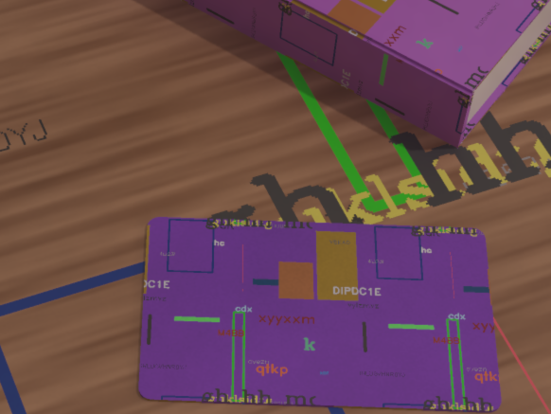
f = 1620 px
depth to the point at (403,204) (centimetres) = 42
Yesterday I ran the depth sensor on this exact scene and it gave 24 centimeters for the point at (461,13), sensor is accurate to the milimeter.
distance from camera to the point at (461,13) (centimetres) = 24
